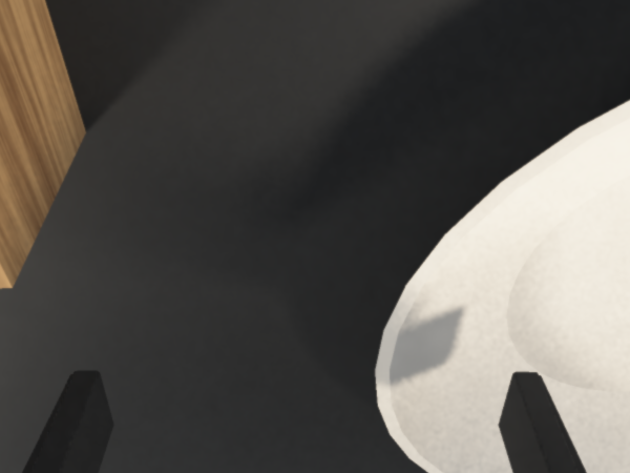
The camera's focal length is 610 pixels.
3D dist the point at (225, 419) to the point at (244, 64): 0.117 metres
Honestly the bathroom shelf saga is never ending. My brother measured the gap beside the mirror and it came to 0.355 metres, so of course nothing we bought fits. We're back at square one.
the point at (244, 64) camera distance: 0.107 metres
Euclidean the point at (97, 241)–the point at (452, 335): 0.083 metres
